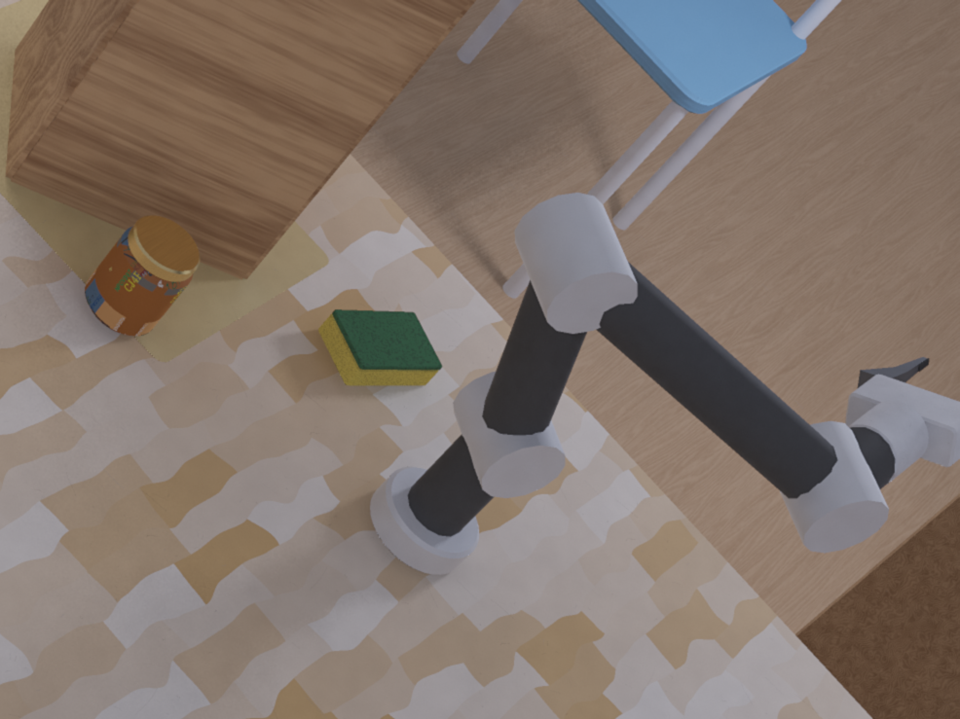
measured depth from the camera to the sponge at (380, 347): 2.65 metres.
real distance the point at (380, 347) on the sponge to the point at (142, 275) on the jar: 0.31 metres.
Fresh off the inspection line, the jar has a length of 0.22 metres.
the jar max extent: 0.22 metres.
